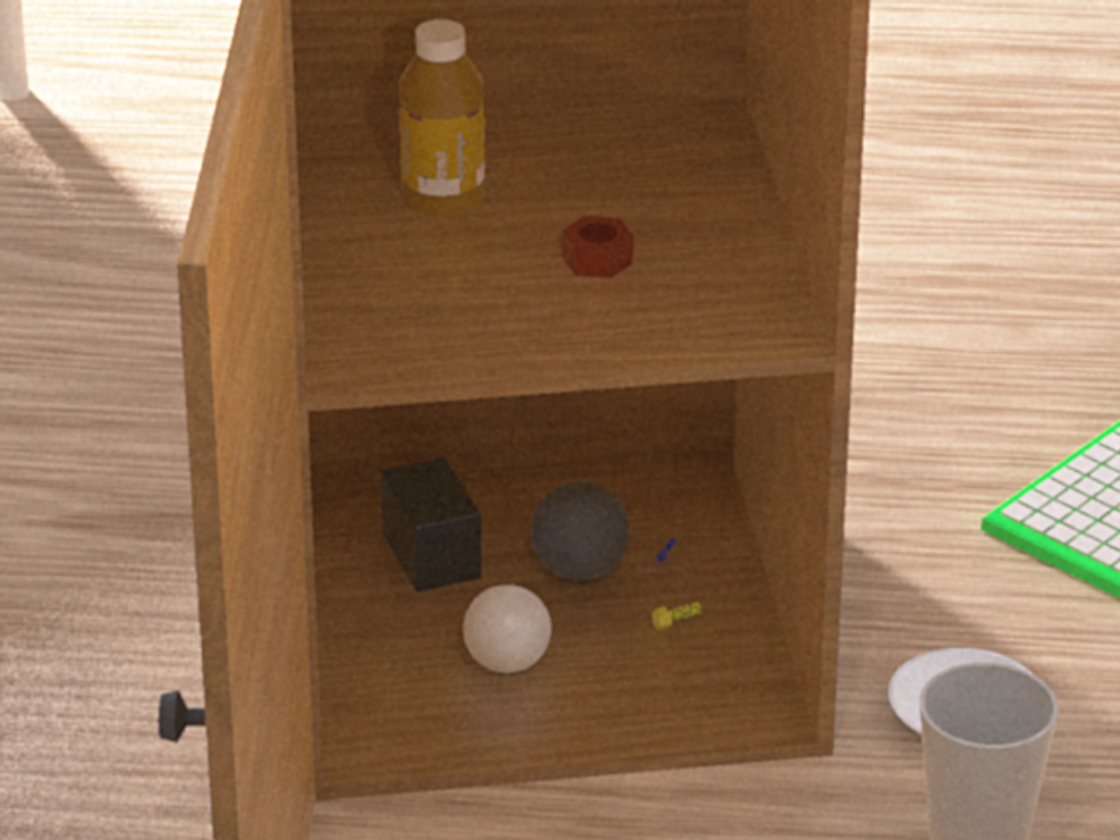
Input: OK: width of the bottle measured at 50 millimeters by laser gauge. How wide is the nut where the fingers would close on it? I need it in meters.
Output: 0.04 metres
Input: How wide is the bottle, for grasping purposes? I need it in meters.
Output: 0.05 metres
